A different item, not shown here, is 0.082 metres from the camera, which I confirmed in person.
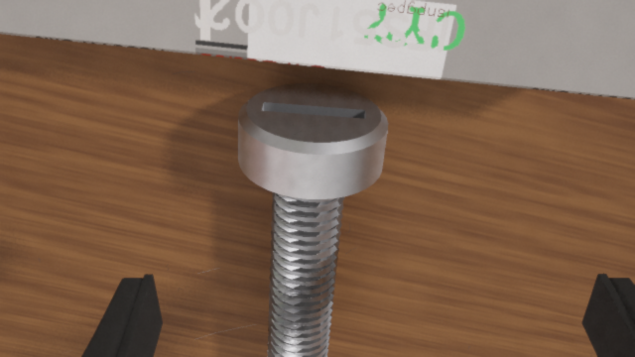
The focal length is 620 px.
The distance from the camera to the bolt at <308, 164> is 0.143 metres.
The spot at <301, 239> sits 0.168 metres from the camera.
